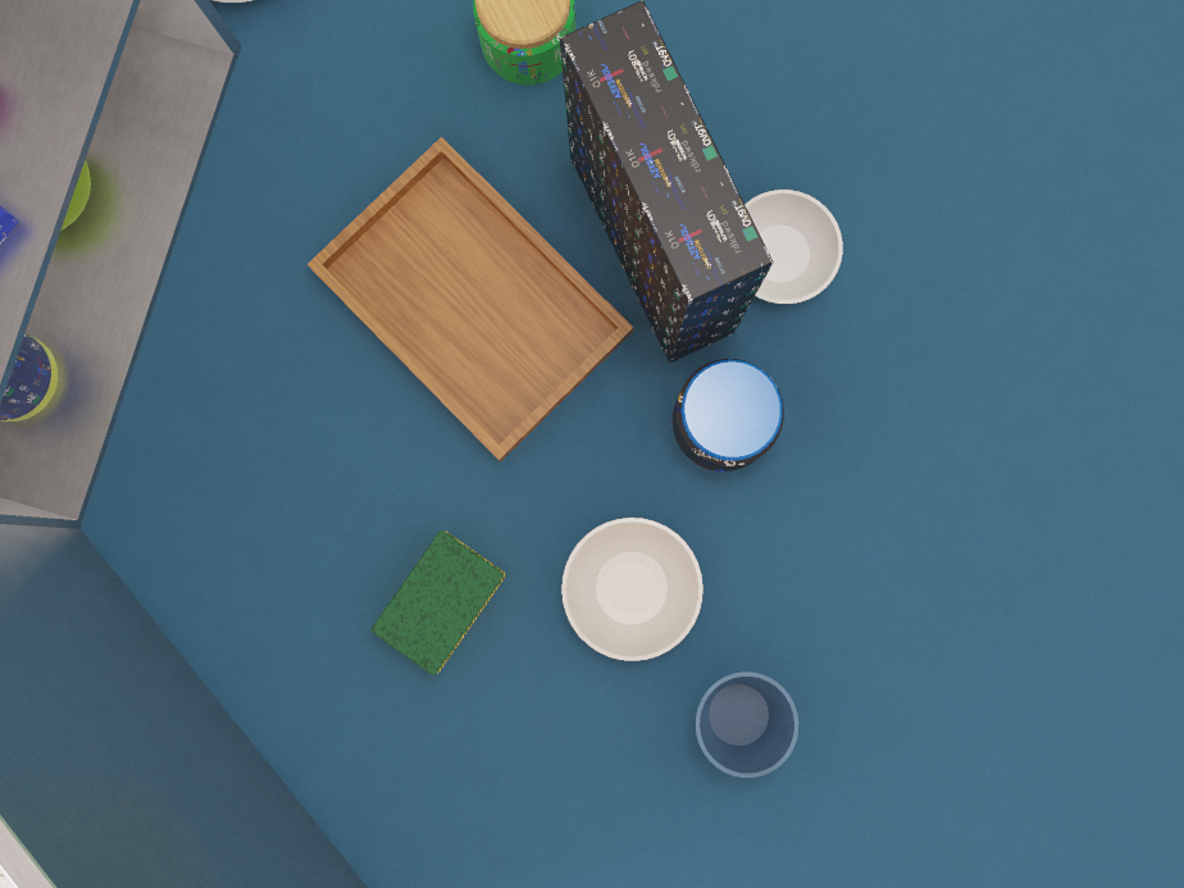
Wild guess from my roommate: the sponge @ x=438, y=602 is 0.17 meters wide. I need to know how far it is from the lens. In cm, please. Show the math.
Actual size ≈ 5.9 cm
Edge pixels: (405, 579), (471, 625)
Apparent size = √((471 − 405)² + (625 − 579)²) = 80 px
Focal length ≈ 1630 px
Distance = focal length × actual size / apparent size = 1630 × 5.9 / 80 = 120.2 cm
